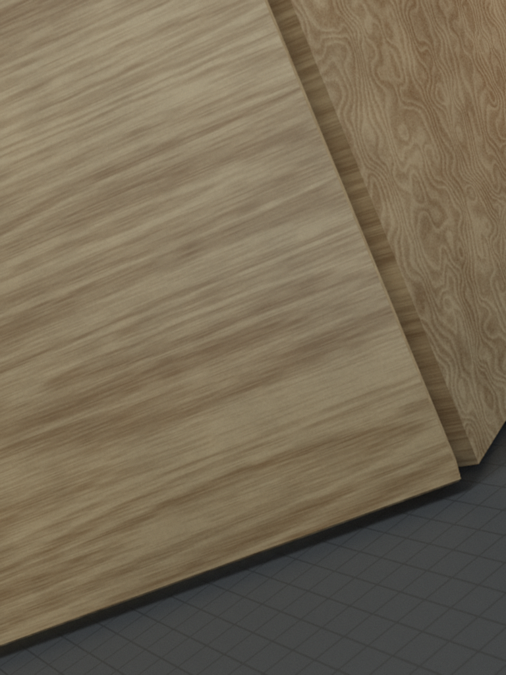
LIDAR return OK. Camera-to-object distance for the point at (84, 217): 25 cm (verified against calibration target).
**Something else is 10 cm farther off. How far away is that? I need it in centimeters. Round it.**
35 cm.

